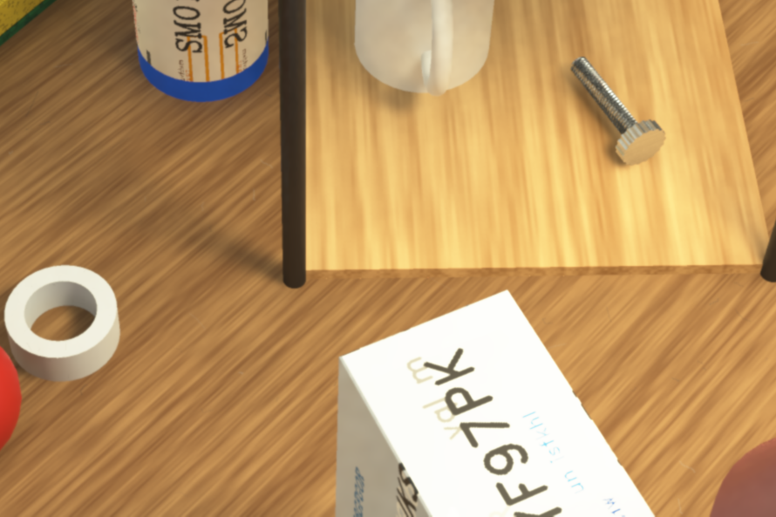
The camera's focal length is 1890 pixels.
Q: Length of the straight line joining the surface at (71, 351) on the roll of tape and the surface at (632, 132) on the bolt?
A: Approximately 27.9 cm.
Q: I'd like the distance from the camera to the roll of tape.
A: About 81.8 cm.
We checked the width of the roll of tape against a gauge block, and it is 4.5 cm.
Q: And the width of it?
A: 4.5 cm wide.
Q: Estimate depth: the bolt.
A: 83.3 cm.
